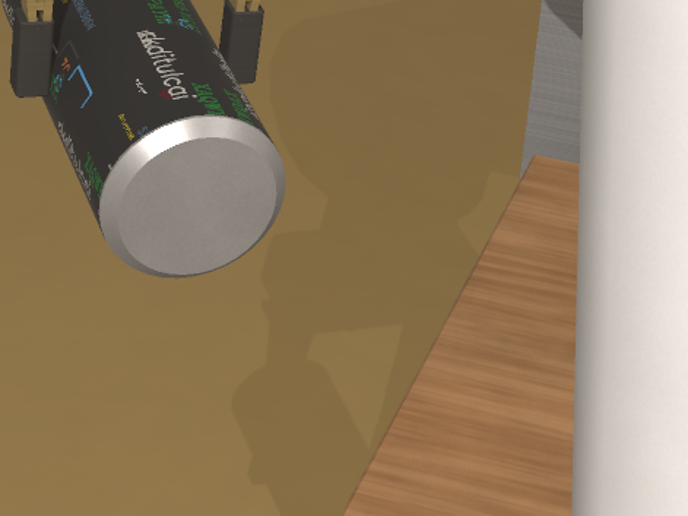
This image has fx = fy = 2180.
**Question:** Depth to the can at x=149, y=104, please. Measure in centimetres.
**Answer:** Roughly 59.2 centimeters.

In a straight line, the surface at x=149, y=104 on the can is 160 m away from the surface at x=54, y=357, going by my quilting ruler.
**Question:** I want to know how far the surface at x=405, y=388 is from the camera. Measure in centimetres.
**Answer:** Roughly 221 centimeters.

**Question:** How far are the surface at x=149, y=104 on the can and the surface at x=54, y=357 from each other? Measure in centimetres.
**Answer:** 160 m can't be right. It looks like about 164.6 centimeters.

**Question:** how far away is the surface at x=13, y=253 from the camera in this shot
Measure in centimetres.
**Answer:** Roughly 237.8 centimeters.

